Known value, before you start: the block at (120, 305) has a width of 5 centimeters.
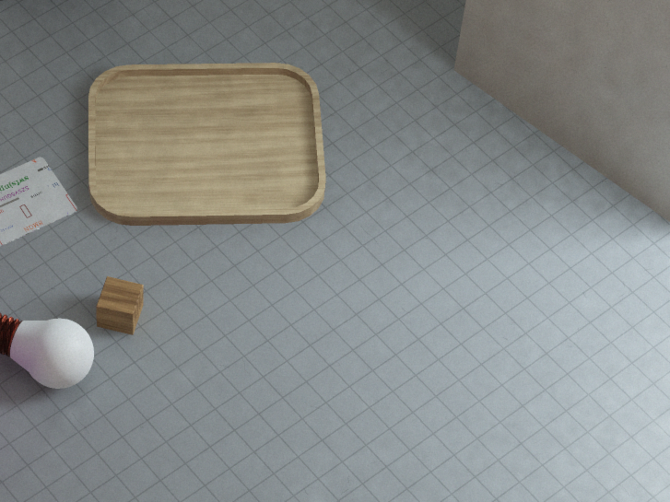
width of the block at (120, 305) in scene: 5 centimeters
